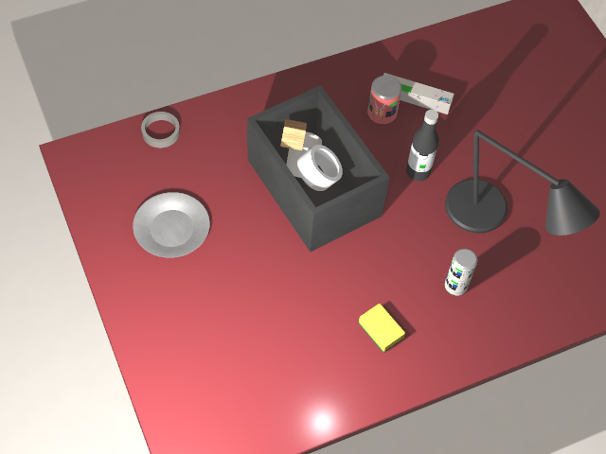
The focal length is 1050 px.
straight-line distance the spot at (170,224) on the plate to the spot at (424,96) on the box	0.7 metres.
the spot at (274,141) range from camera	2.5 metres.
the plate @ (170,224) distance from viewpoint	2.5 metres.
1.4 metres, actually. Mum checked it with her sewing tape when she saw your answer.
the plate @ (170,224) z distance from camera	1.4 metres.
